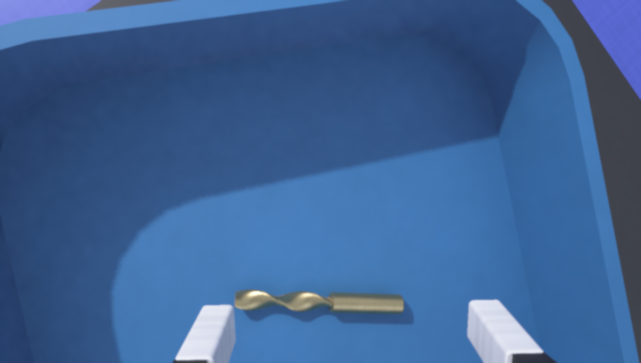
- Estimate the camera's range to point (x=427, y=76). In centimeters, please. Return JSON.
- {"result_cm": 24.1}
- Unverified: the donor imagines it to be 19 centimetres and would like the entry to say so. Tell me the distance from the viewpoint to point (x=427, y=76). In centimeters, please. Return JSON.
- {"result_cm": 24.1}
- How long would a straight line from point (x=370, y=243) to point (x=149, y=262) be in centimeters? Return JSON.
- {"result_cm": 10.9}
